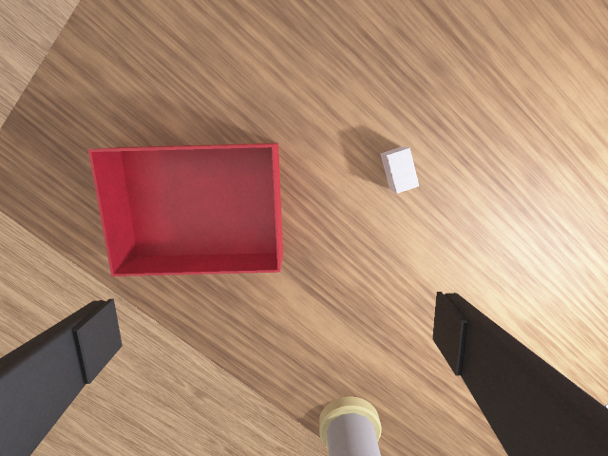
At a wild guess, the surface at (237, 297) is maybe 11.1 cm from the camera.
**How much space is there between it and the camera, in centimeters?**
45.9

